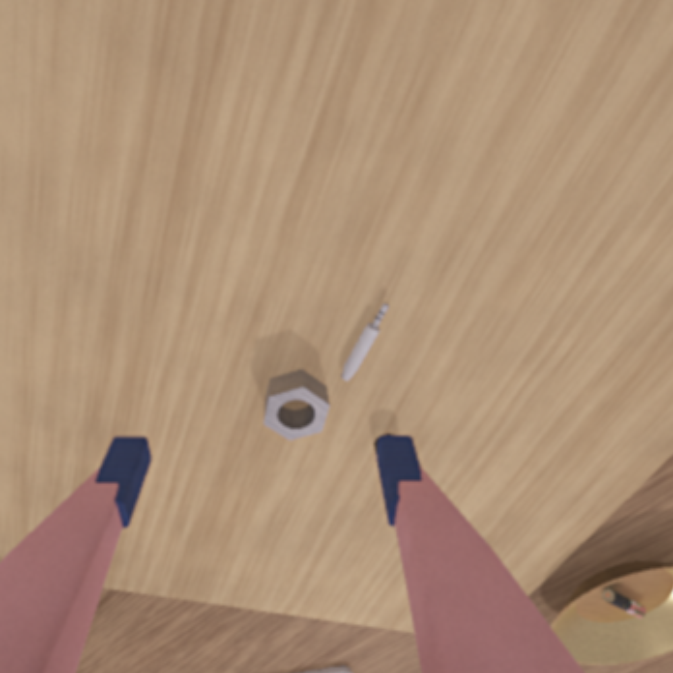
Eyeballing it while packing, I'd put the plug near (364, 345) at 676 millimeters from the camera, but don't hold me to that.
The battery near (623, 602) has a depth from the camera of 405 millimeters.
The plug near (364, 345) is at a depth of 260 millimeters.
